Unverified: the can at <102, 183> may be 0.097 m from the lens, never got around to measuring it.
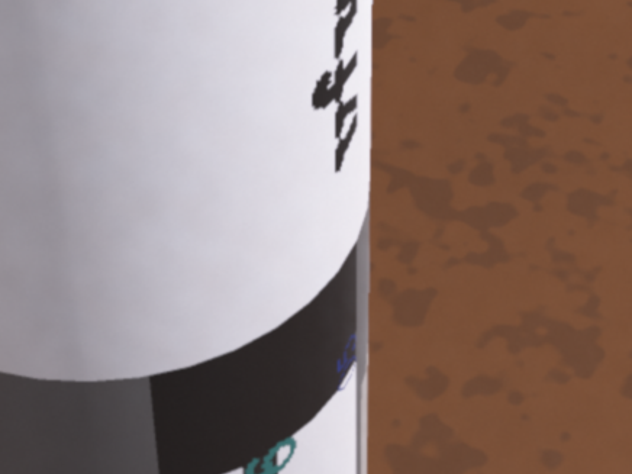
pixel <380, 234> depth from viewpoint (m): 0.325
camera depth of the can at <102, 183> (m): 0.175
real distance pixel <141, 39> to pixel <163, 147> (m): 0.012
